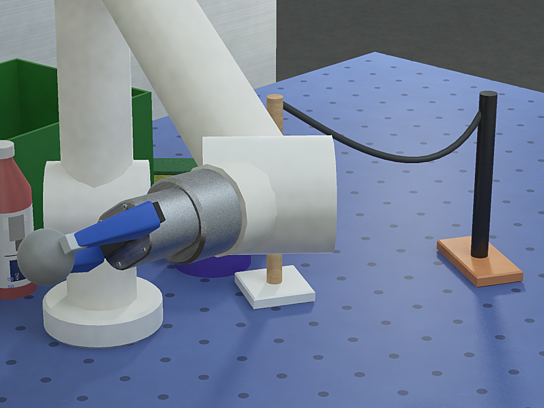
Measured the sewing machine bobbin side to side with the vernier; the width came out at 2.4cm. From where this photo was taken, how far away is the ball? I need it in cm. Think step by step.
Real span: about 3.6 cm
Edge pixels: (20, 271), (61, 247)
Span in the image = sqrt((61 - 20)^2 + (271 - 247)^2) = 48 px
Focal length: about 1500 px
Distance from the camera = focal length * real span / span in the image = 1500 * 3.6 / 48 = 112.5 cm
